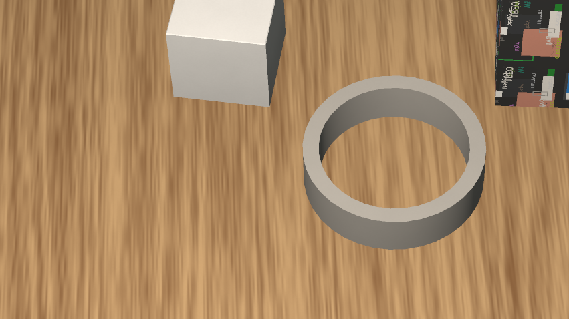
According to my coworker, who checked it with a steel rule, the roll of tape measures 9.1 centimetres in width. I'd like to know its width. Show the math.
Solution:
Actual size = 9.1 cm, as given
There's nothing to calculate: the width is 9.1 cm.
